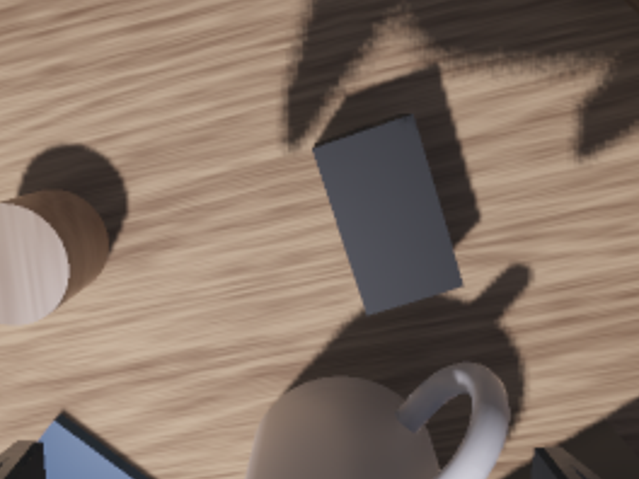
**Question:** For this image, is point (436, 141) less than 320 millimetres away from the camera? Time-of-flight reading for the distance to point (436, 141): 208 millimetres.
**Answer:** yes

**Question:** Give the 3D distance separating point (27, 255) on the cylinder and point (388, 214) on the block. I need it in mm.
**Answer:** 100 millimetres

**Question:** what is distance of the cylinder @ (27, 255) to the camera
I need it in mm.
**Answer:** 180 millimetres

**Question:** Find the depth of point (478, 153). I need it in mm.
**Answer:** 209 millimetres

